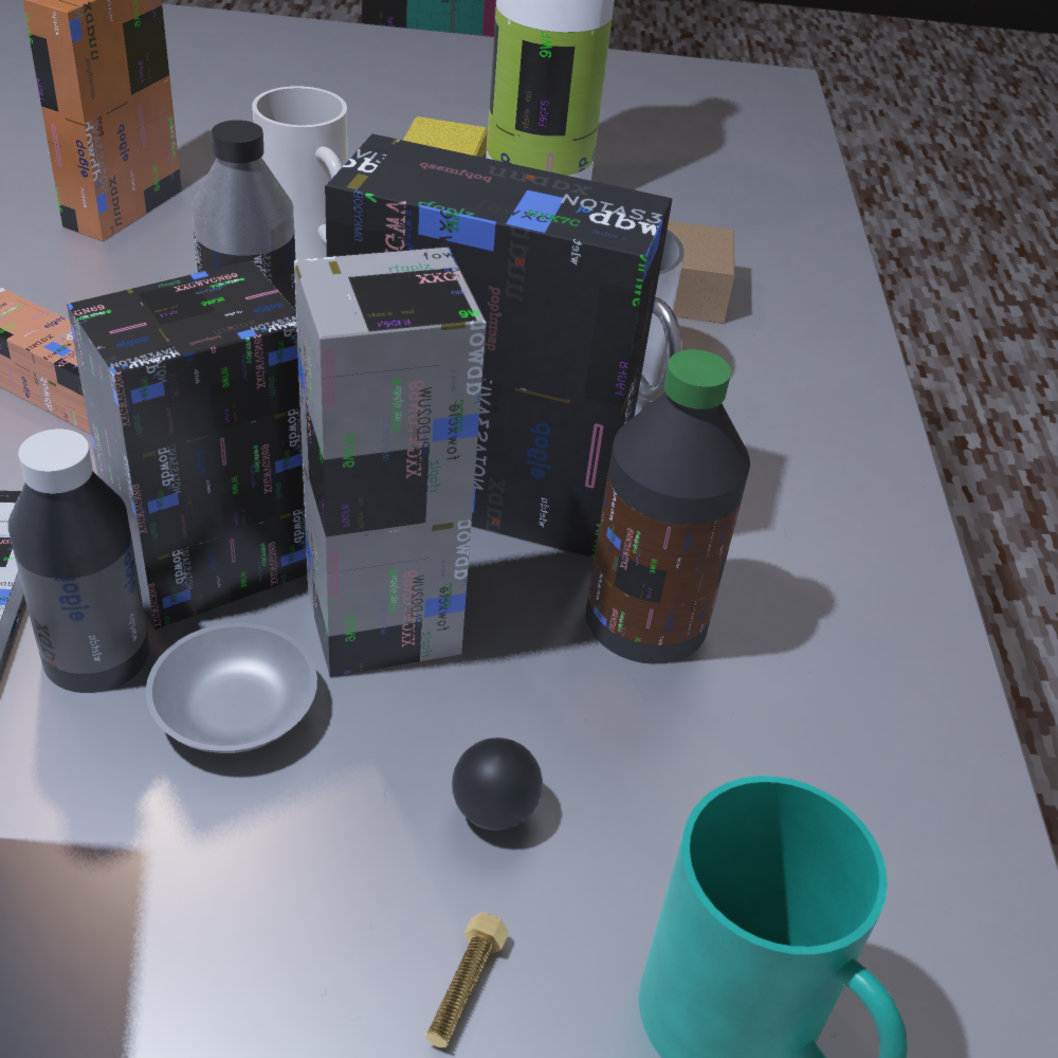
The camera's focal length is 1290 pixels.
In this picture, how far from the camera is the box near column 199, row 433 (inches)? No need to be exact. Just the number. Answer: 24
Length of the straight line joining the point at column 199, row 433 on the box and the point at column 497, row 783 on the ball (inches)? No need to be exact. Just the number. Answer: 9
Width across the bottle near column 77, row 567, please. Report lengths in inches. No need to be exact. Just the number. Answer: 2
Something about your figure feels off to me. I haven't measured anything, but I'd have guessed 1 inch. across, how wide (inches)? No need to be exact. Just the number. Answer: 2
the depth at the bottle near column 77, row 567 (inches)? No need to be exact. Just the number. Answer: 23
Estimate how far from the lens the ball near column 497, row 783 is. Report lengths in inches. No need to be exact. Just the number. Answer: 23
